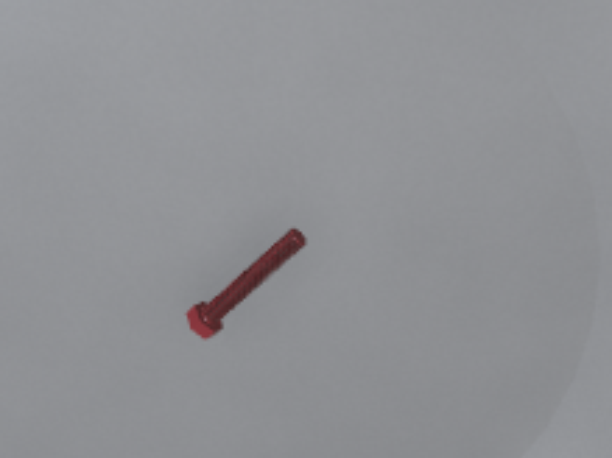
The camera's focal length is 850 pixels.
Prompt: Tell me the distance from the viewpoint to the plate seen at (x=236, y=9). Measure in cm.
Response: 10.1 centimetres

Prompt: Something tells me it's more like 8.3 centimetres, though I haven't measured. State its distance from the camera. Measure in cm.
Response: 10.1 centimetres

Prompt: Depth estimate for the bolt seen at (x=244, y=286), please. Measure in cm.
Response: 11.6 centimetres

